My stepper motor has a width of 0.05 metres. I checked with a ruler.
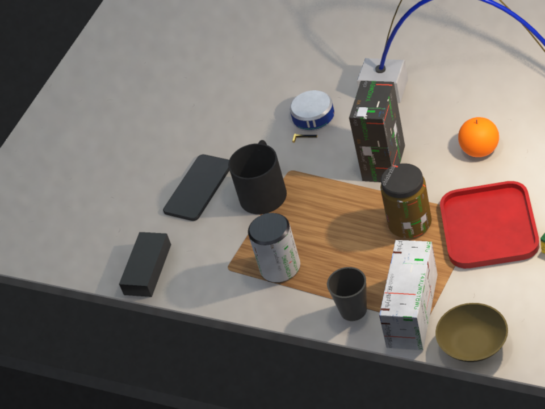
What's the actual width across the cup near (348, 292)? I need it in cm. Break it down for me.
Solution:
Depth ≈ 221.8 cm
Opposite edges: (330, 293), (366, 293)
Apparent size = 366 − 330 = 36 px
Focal length ≈ 1330 px
True size = depth × apparent size / focal length = 221.8 × 36 / 1330 = 6.0 cm
